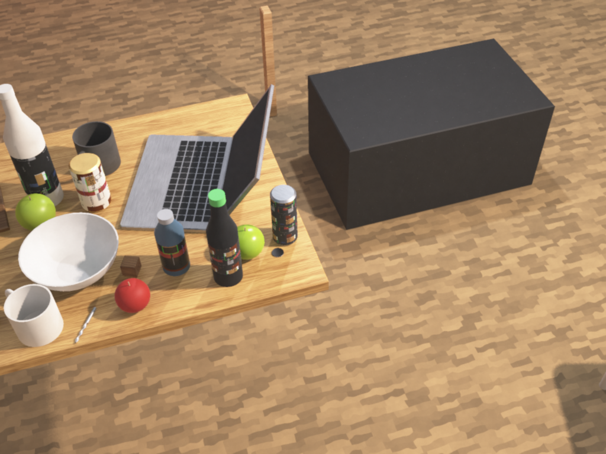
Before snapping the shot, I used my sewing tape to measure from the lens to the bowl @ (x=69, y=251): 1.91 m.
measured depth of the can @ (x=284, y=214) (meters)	1.83
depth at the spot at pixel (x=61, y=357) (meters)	1.73
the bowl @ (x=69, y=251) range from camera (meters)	1.91
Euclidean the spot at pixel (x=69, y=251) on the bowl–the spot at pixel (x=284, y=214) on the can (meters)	0.58
